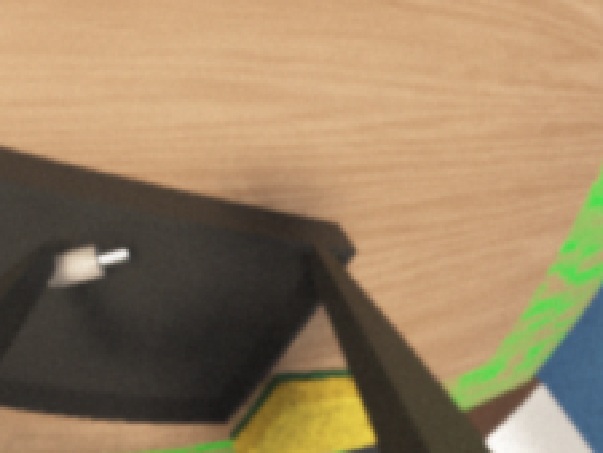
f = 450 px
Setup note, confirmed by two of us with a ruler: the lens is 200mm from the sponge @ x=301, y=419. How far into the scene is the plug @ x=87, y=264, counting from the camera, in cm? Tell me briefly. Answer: 11.4 cm from the camera.
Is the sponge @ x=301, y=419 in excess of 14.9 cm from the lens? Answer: Yes.
